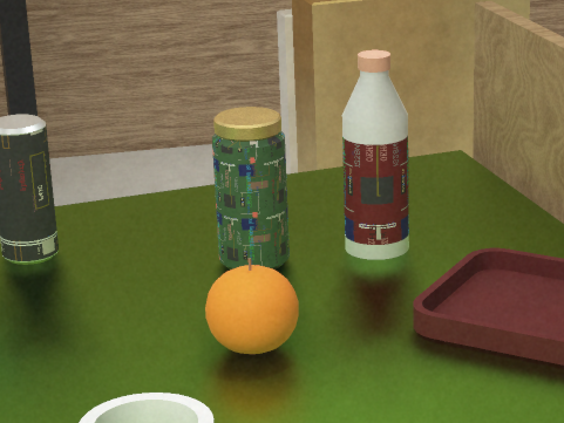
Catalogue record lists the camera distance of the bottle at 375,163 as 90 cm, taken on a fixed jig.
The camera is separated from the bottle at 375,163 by 90 cm.
